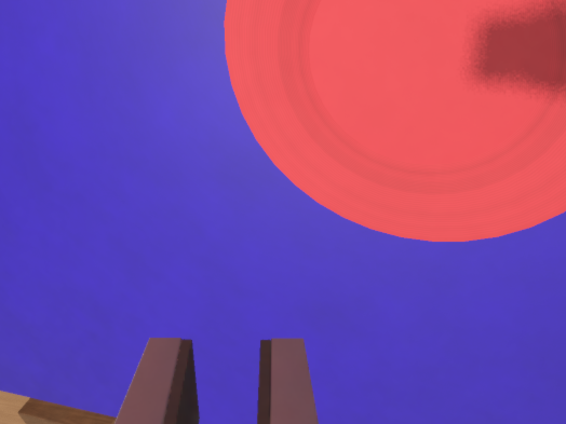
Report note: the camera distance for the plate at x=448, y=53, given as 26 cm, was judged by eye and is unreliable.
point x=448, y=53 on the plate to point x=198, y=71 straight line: 14.7 cm.
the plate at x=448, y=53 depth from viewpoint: 25.9 cm.
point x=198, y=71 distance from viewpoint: 32.6 cm.
